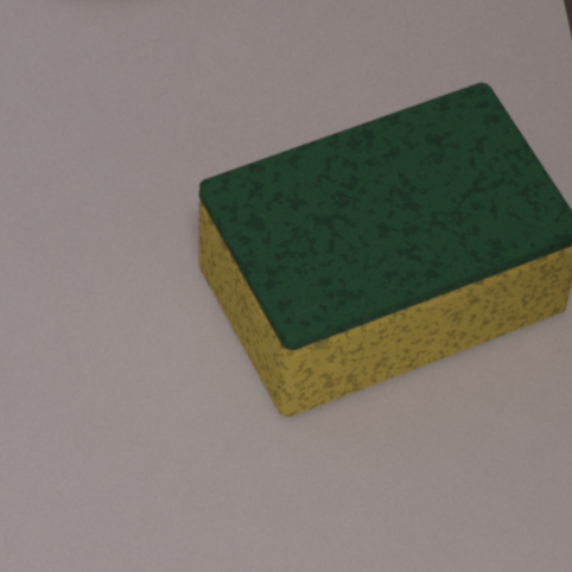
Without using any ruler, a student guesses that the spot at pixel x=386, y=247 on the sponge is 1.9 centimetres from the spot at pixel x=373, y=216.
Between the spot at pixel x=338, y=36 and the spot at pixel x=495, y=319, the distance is 11.5 centimetres.
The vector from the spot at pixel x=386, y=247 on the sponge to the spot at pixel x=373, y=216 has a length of 1 centimetre.
